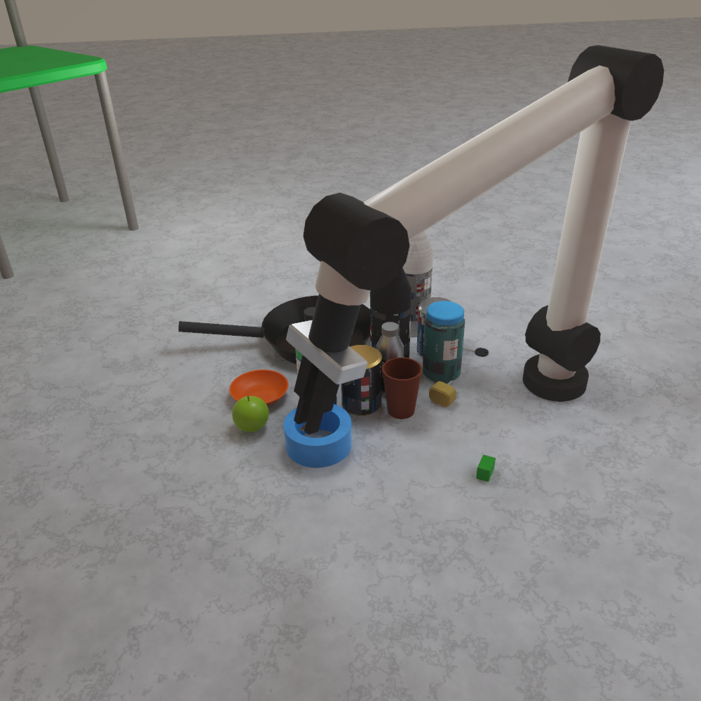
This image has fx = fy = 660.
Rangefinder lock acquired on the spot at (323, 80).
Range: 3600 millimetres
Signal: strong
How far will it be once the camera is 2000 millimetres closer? 1600 millimetres
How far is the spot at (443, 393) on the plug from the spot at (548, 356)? 203 millimetres
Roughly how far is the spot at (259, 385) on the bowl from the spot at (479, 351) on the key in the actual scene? 453 millimetres
